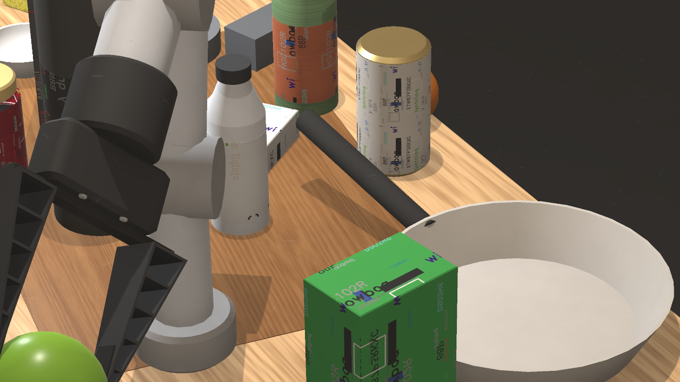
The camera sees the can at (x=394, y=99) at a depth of 1.93 metres.
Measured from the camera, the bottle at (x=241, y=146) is 1.85 metres away.
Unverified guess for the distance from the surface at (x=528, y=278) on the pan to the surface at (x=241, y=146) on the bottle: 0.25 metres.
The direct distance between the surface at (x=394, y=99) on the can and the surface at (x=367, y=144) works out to 0.06 metres.
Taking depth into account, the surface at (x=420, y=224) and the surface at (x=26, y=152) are 0.41 metres apart.
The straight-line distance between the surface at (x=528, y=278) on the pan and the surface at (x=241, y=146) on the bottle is 0.26 metres.
